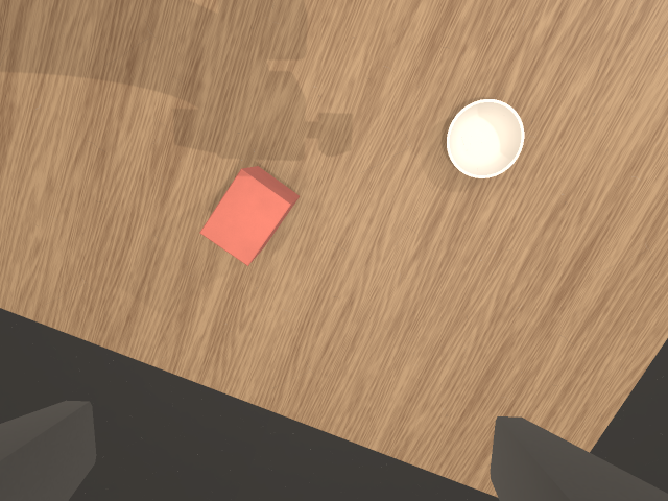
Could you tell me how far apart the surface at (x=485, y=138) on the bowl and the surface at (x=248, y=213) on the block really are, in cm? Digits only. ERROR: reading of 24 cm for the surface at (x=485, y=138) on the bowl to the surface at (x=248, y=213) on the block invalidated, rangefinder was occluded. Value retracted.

26

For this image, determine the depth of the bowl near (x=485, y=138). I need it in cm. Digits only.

42.6

